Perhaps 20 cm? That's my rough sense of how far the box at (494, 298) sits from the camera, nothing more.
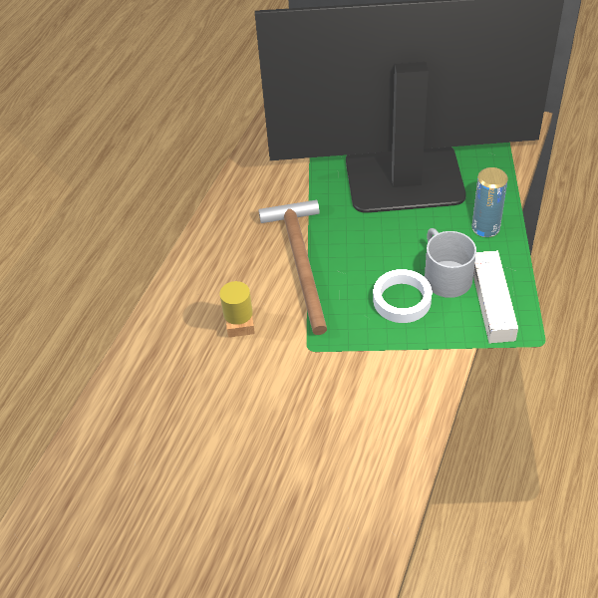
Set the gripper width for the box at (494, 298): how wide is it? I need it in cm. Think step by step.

Distance ≈ 165.3 cm
Edge pixels: (480, 300), (509, 293)
Size in pixels = √((509 − 480)² + (300 − 293)²) = 30 px
Focal length ≈ 960 px
Physical size = distance × size in pixels ÷ focal length = 165.3 × 30 ÷ 960 = 5.2 cm
